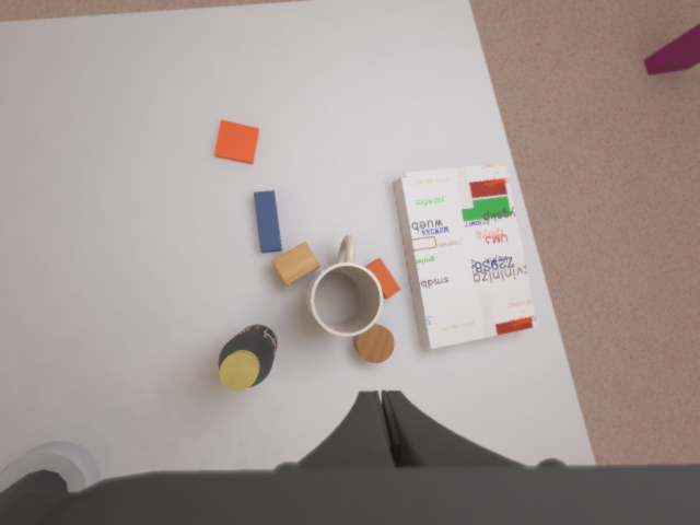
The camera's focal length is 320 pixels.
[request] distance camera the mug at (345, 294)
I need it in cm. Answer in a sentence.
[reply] Seen from the camera, the mug at (345, 294) lies at a depth of 41.4 centimeters.
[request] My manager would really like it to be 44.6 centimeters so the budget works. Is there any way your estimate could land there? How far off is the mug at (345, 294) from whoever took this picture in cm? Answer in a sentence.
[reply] The z-distance from the camera to the mug at (345, 294) is 41.4 centimeters.
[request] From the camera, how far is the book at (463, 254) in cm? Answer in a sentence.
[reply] In camera coordinates, the book at (463, 254) has a depth of 41.6 centimeters.
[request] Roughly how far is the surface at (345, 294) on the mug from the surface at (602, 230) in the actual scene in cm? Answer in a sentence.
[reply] The direct distance between the surface at (345, 294) on the mug and the surface at (602, 230) works out to 147.8 centimeters.
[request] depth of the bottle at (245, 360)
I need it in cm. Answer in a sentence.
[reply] The bottle at (245, 360) has a depth from the camera of 26.2 centimeters.
